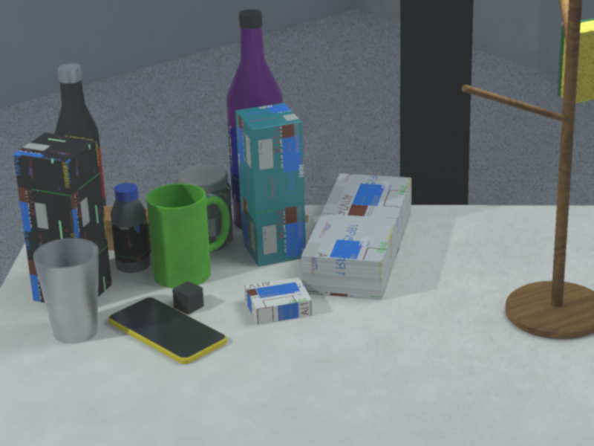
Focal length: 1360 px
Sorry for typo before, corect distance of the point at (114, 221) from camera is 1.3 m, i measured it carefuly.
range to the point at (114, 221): 1.3 m
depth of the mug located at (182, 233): 1.3 m
